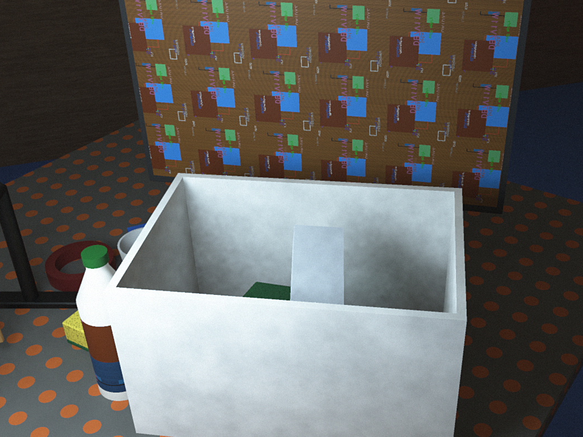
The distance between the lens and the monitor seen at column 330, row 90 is 0.998 m.
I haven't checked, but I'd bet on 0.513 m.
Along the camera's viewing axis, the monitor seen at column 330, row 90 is 0.998 m out.
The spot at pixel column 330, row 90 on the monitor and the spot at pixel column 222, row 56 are 0.158 m apart.
